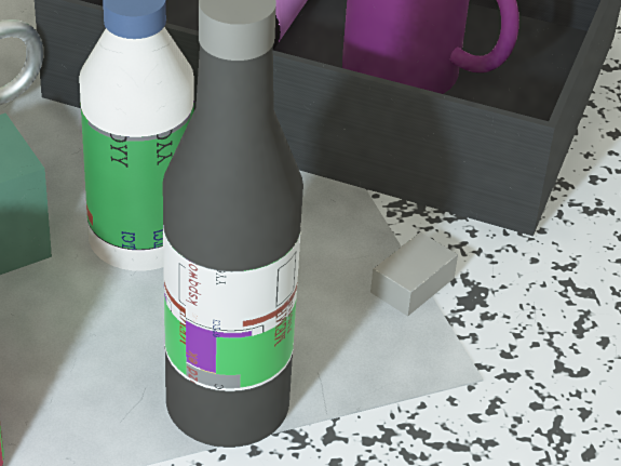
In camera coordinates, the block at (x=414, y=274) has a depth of 80.2 cm.
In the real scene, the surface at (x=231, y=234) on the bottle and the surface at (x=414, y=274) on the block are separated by 18.2 cm, point to point.
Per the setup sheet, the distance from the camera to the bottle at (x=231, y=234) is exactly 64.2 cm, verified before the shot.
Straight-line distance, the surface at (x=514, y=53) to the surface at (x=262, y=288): 36.2 cm.
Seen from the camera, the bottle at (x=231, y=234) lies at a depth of 64.2 cm.
